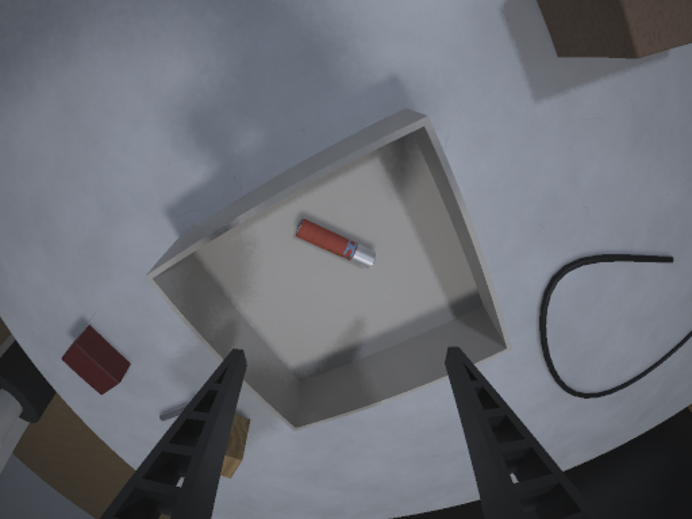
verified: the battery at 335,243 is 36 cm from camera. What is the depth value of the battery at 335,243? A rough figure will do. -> 36 cm
